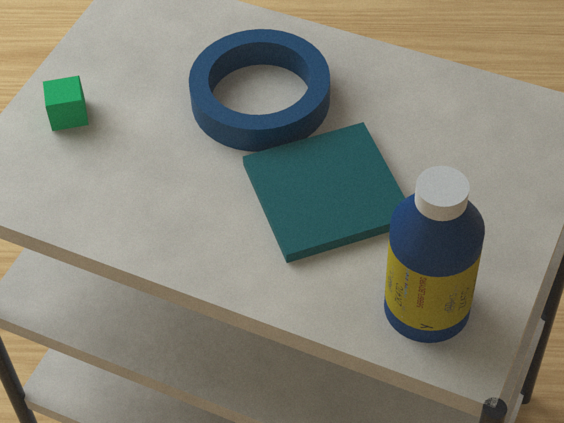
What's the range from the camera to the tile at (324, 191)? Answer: Somewhere near 774 mm.
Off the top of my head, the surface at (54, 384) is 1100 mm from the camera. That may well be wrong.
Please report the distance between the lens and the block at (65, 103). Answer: 810 mm.
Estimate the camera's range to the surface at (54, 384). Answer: 1024 mm or so.
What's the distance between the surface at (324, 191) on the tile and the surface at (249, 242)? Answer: roughly 64 mm
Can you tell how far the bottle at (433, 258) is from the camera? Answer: Roughly 639 mm.
